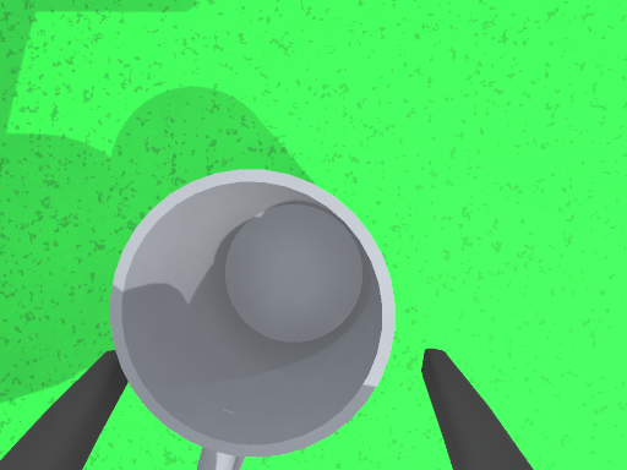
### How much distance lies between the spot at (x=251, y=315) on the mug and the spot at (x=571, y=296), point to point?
5.7 inches

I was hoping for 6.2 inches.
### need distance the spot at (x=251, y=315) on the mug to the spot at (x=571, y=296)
5.7 inches

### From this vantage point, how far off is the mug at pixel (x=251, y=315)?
7.4 inches

